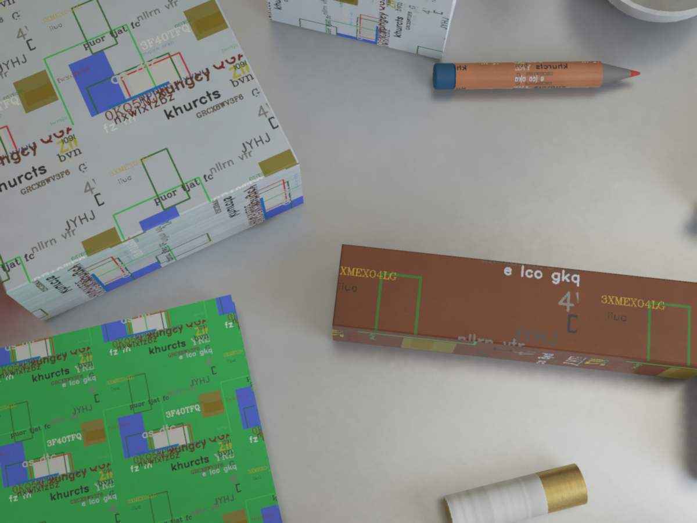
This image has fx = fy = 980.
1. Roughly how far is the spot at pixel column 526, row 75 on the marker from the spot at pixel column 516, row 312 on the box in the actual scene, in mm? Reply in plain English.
I'd say 148 mm.
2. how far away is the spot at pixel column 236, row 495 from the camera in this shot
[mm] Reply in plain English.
Looks like 492 mm.
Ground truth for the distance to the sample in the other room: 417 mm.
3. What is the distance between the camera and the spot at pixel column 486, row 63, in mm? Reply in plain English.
It's 566 mm away.
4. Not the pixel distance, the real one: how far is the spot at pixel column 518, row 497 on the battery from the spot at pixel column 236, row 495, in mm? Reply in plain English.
142 mm or so.
